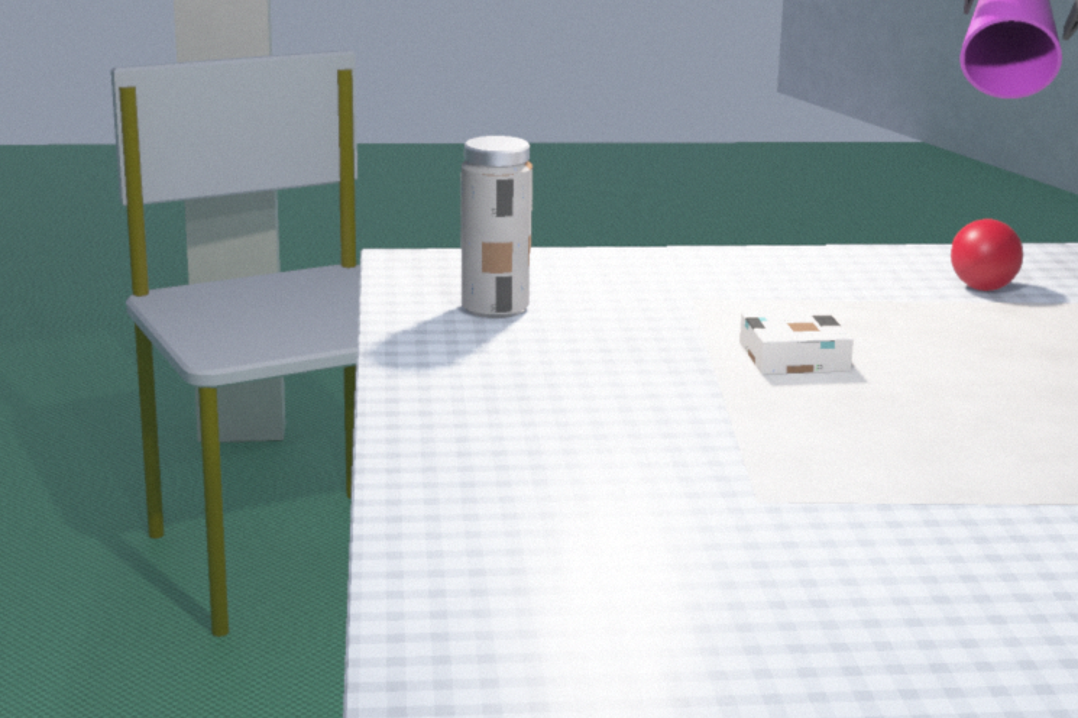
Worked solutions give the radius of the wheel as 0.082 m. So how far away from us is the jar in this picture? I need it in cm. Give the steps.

Real span ≈ 15.8 cm
Edge pixels: (497, 136), (497, 317)
Apparent span = 317 − 136 = 181 px
Focal length ≈ 1690 px
Depth = focal length × real span ÷ apparent span = 1690 × 15.8 ÷ 181 = 147.5 cm
